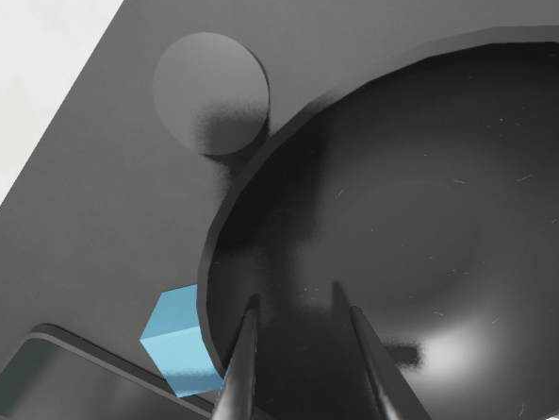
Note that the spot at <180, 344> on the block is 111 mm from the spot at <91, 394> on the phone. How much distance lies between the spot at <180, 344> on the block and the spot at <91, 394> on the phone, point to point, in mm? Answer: 111
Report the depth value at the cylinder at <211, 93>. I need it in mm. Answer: 101
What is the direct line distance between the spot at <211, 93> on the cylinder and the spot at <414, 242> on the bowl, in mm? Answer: 128
